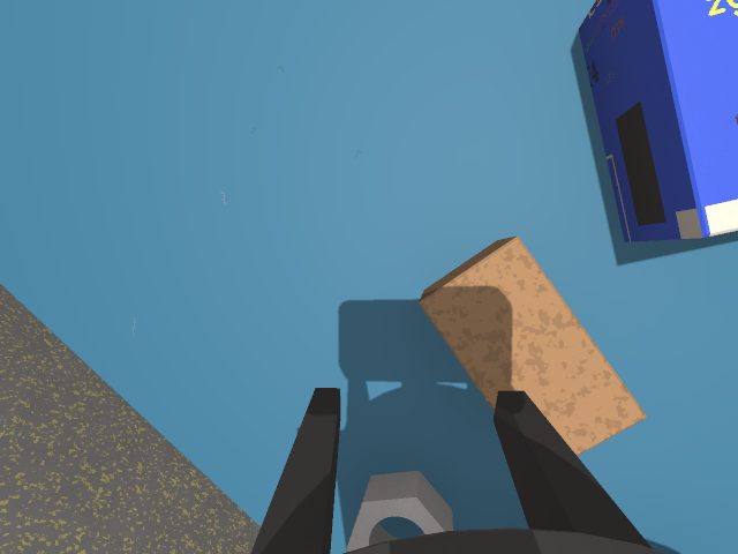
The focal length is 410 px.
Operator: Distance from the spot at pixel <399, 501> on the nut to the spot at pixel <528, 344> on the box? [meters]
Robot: 0.087
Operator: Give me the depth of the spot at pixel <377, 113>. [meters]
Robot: 0.176
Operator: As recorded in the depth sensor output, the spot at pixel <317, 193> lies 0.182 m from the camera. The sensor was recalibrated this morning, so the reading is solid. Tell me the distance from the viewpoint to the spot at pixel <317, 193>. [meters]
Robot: 0.182
